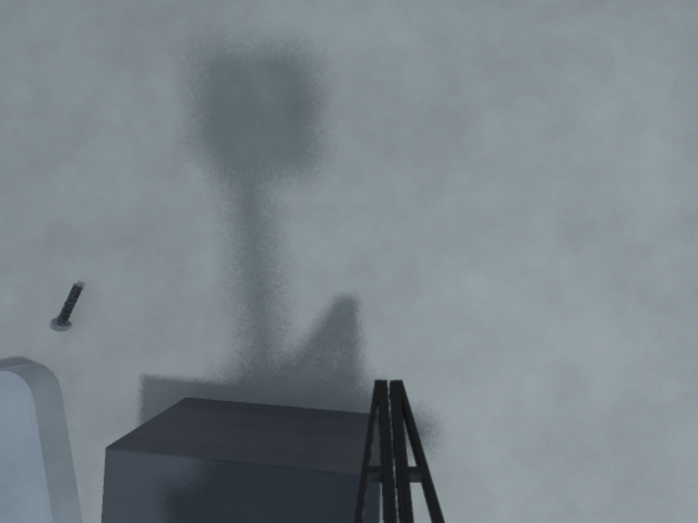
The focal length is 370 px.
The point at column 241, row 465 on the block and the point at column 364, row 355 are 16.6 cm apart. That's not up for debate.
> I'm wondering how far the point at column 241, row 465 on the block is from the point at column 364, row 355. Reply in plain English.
16.6 cm
